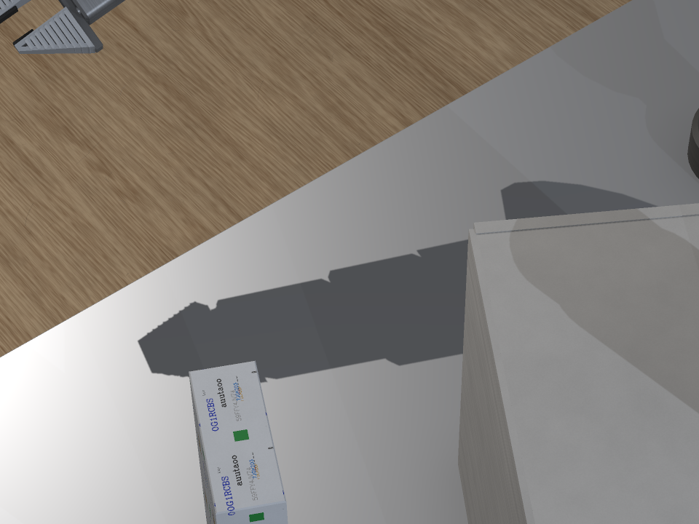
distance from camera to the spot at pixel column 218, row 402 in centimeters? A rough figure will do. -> 110 cm
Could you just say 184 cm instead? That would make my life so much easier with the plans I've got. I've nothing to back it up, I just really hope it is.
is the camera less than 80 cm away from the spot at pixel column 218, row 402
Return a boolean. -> false
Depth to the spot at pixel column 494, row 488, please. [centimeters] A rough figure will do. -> 110 cm
